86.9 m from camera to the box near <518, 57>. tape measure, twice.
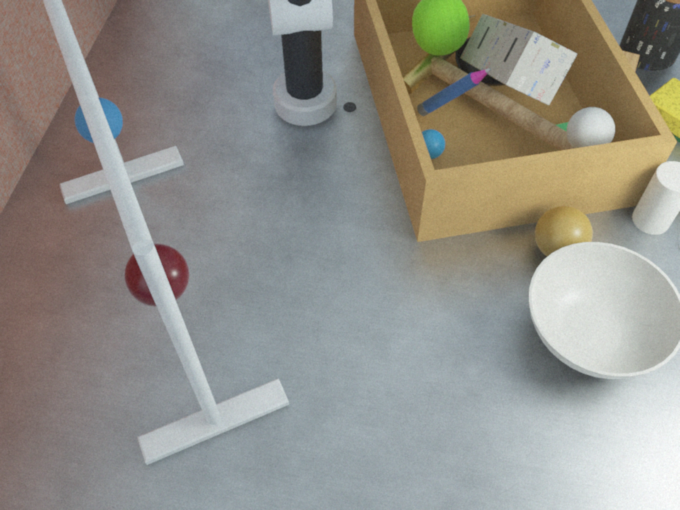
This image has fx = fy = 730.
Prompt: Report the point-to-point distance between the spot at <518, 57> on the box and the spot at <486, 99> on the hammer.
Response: 13 centimetres

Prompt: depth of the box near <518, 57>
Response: 86.9 m can't be right. It looks like about 86.9 centimetres.

